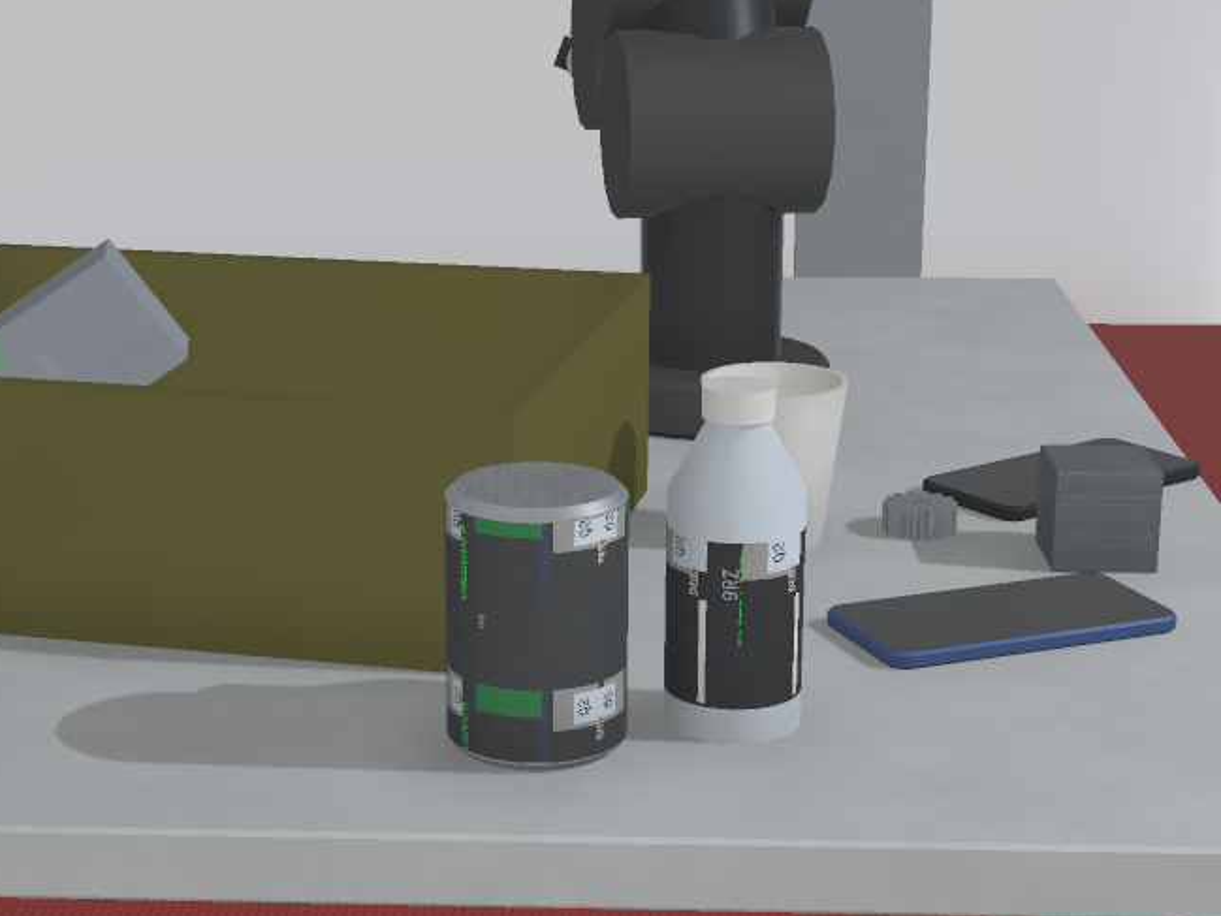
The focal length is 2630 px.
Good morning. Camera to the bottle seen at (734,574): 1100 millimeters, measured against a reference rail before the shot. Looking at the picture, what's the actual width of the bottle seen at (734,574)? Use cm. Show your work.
Depth = 110.0 cm (as stated)
Endpoints: (667, 559), (805, 561)
Apparent size = √((805 − 667)² + (561 − 559)²) = 138 px
Actual size = depth × apparent size / focal length = 110.0 × 138 / 2630 = 5.8 cm
